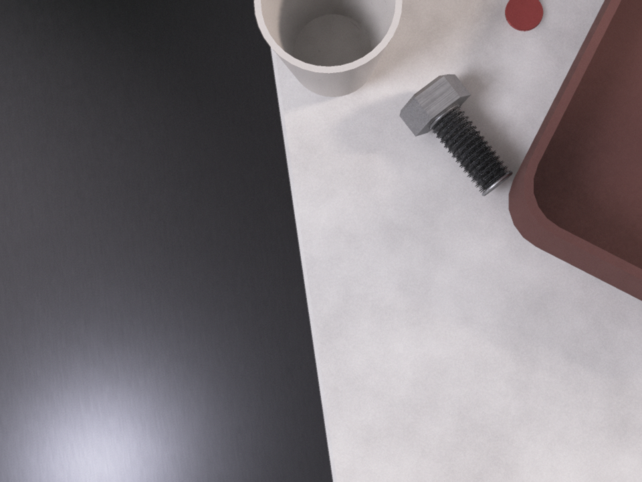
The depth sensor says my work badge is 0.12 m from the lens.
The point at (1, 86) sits 1.38 m from the camera.
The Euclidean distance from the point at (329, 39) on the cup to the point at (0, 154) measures 0.96 m.
